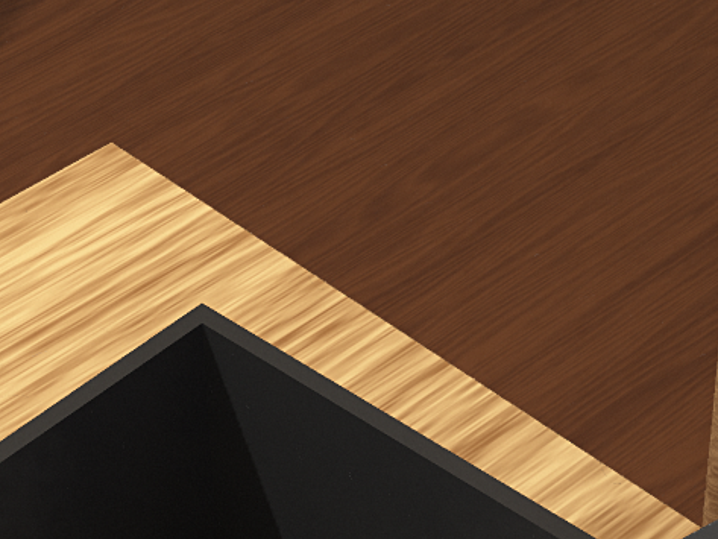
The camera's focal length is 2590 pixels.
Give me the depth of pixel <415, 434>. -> 43.6 in
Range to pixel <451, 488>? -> 43.1 in
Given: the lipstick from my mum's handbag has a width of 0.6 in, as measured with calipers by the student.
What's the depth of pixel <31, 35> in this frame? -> 126.9 in
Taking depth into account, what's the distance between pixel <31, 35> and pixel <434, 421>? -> 74 in
